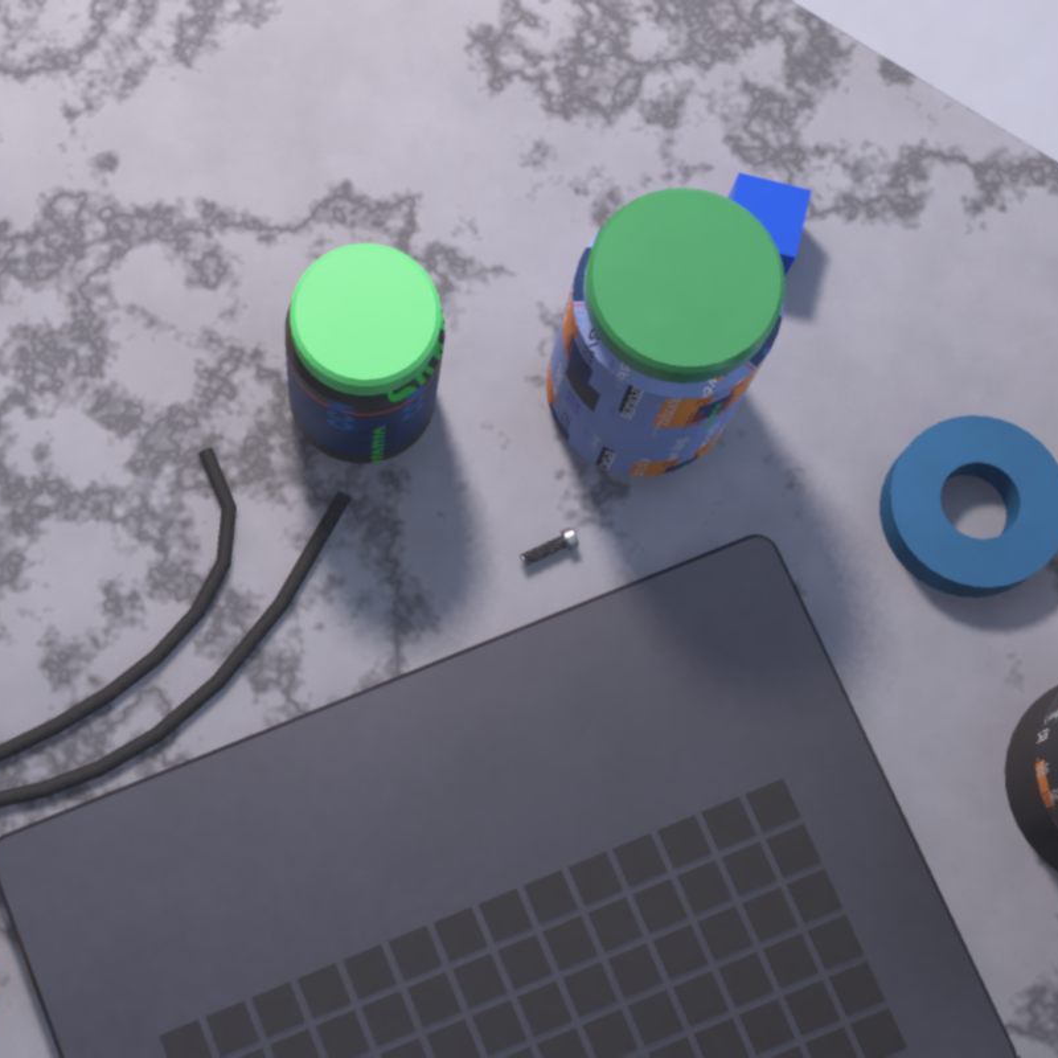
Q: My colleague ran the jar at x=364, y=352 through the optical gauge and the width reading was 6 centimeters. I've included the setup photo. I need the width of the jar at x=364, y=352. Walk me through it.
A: Physical size = 6.0 cm (from the question)
So the width is 6.0 cm.
